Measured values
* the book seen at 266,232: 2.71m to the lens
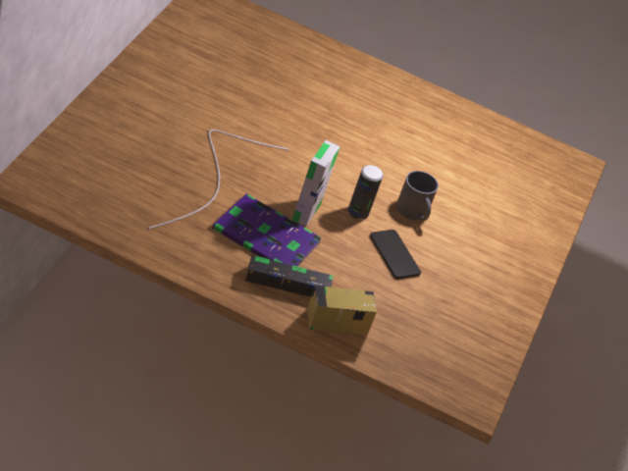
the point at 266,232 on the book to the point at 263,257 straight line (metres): 0.06
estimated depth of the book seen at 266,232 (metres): 2.71
